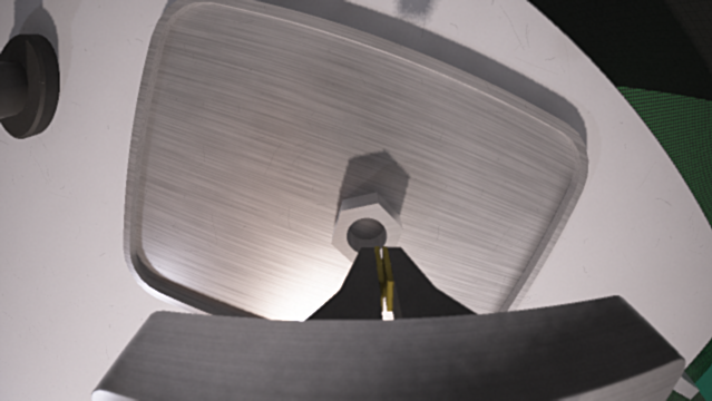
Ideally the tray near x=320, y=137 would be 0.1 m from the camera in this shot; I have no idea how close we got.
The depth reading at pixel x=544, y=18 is 0.18 m.
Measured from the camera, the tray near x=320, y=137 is 0.21 m away.
